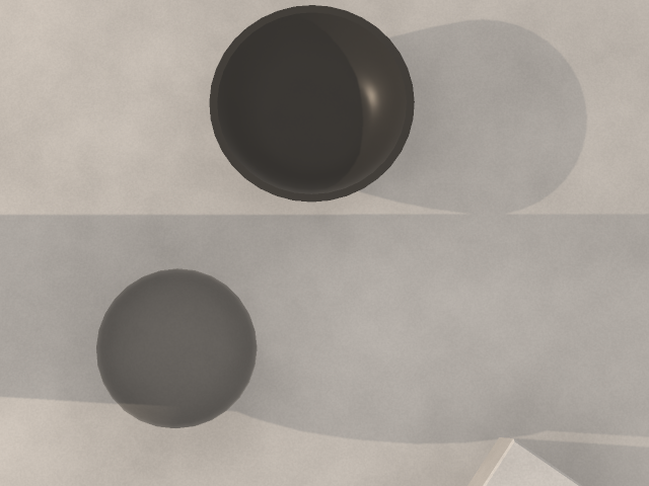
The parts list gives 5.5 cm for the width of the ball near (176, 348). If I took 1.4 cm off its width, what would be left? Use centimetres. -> 4.1 cm
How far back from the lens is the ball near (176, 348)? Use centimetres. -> approximately 34.3 cm
